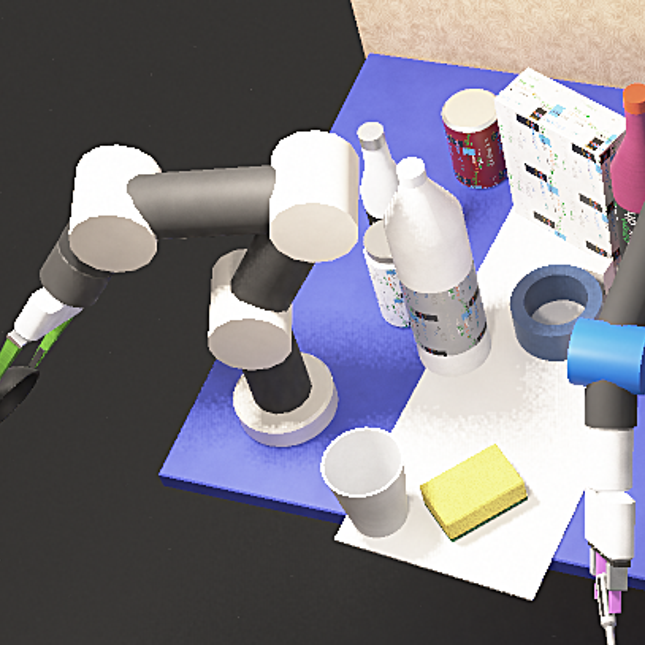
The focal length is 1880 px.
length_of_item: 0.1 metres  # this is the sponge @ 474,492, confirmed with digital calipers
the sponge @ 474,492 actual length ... 0.1 metres
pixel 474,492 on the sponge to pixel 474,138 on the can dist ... 0.47 metres
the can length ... 0.12 metres
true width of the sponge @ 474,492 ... 0.07 metres
